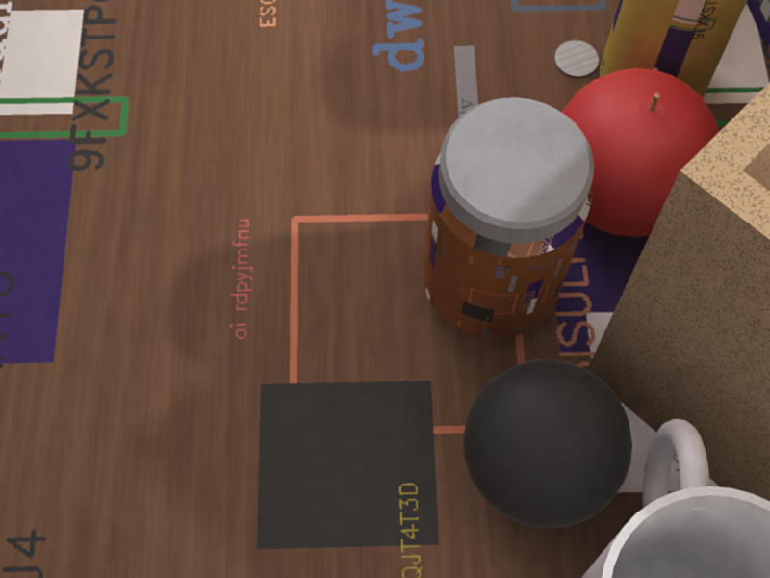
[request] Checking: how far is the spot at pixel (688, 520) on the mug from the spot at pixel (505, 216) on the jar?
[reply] ~128 mm.
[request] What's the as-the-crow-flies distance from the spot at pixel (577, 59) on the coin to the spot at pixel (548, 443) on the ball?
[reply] ~233 mm.
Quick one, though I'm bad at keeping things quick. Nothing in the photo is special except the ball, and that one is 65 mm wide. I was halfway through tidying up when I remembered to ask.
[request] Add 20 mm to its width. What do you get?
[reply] 85 mm.
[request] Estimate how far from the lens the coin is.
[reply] ~580 mm.
